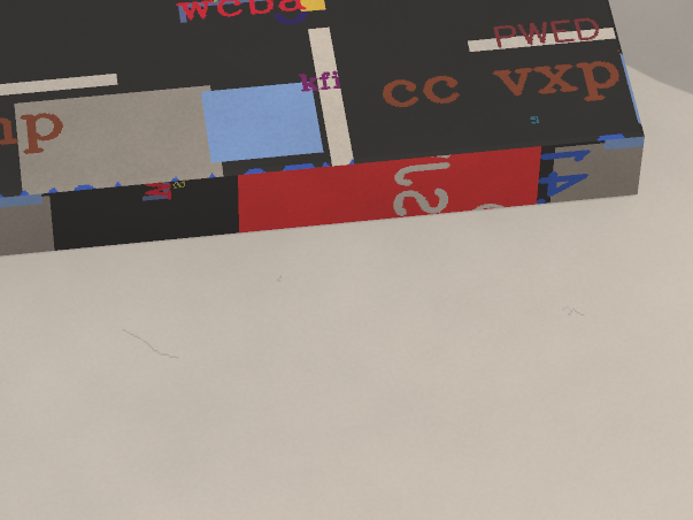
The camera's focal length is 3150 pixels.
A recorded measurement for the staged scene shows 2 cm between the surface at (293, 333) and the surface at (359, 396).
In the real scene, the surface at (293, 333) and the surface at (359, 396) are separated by 2 cm, point to point.
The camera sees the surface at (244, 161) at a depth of 62 cm.
